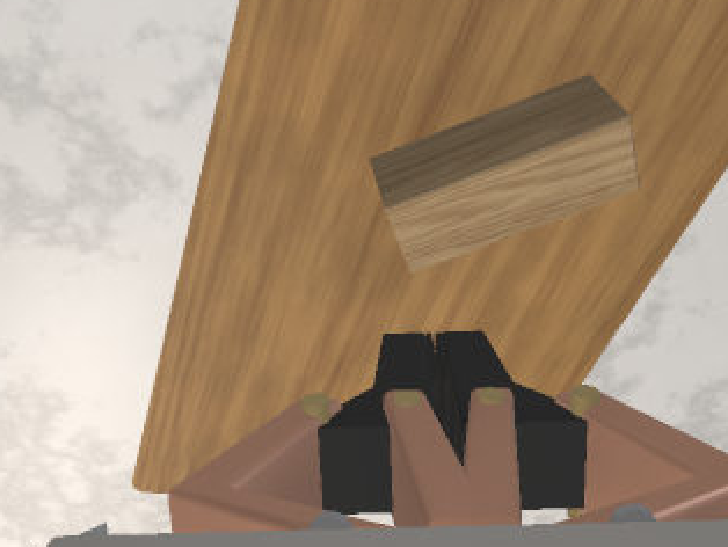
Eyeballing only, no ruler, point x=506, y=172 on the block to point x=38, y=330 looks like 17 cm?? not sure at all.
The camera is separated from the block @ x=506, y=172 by 27 cm.
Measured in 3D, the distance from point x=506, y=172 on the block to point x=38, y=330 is 23 cm.
